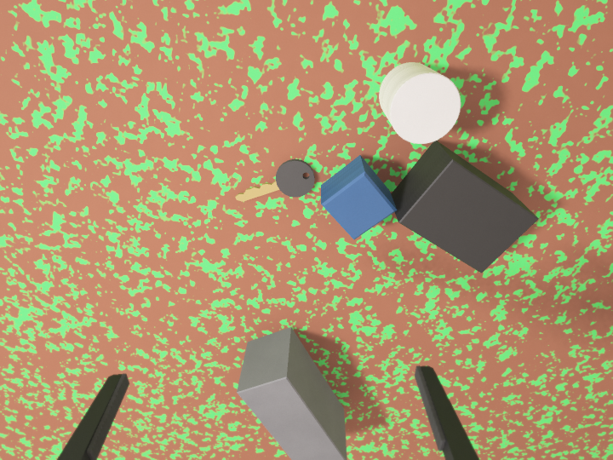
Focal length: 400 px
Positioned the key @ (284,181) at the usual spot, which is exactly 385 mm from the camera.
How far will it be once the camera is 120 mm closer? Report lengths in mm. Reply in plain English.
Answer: That comes to 265 mm.
